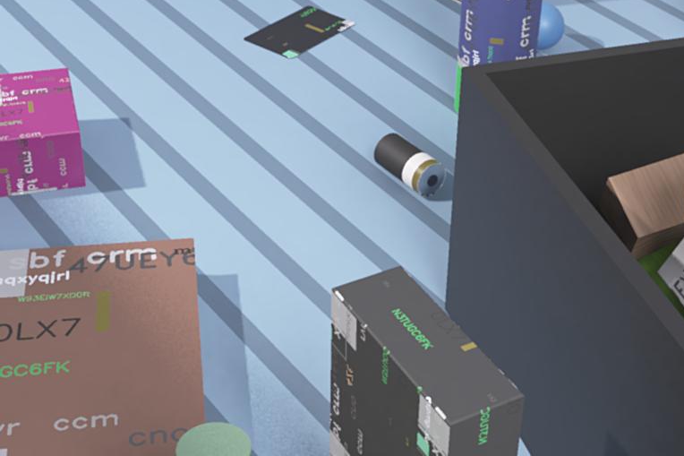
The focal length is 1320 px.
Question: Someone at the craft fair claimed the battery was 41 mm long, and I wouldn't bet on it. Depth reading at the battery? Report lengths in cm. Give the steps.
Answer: True size ≈ 5.6 cm
Endpoints: (378, 142), (441, 186)
Apparent size = √((441 − 378)² + (186 − 142)²) = 77 px
Distance = focal length × true size ÷ apparent size = 1320 × 5.6 ÷ 77 = 96.0 cm
